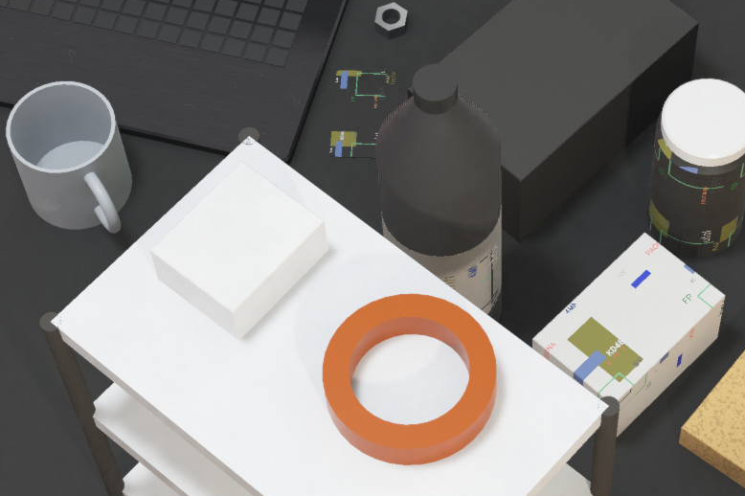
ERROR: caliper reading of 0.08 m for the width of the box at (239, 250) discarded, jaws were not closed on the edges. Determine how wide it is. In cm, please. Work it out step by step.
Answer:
Distance: about 139.8 cm
Edges: (188, 302), (291, 197)
Span in pixels = sqrt((291 - 188)^2 + (302 - 197)^2) = 147 px
Focal length: about 2170 px
True span = distance * span in pixels / focal length = 139.8 * 147 / 2170 = 9.5 cm
